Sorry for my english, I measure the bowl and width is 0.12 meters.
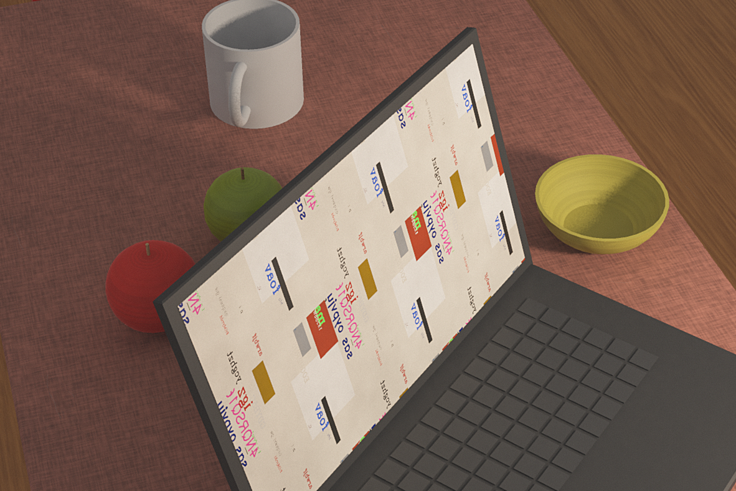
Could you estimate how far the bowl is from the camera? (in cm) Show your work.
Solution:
Real size ≈ 12.0 cm (given)
Edge pixels: (537, 204), (668, 204)
Size in pixels = 668 − 537 = 131 px
Focal length ≈ 1480 px
Distance = focal length × real size / size in pixels = 1480 × 12.0 / 131 = 135.6 cm
